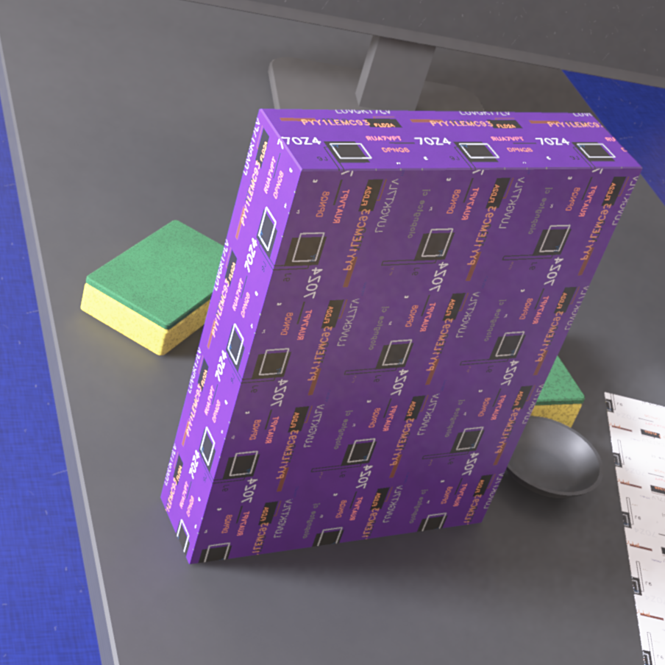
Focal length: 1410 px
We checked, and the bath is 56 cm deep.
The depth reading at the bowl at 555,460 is 100.7 cm.
